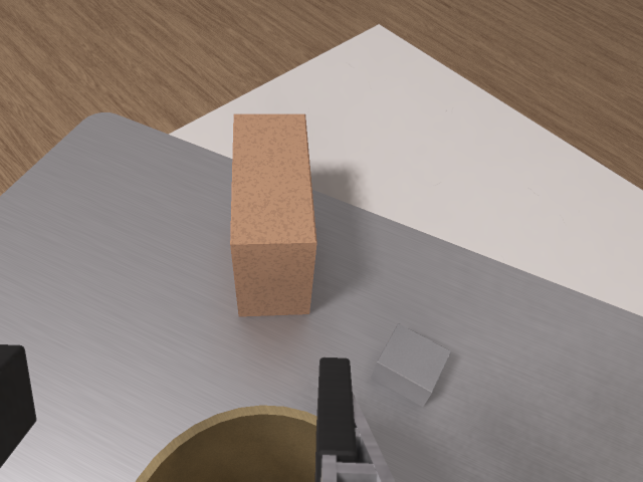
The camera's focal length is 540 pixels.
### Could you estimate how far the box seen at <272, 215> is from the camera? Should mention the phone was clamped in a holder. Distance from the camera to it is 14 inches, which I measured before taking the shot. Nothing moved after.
14 inches

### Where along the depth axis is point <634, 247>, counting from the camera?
19.2 inches

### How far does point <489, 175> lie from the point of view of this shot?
20.8 inches

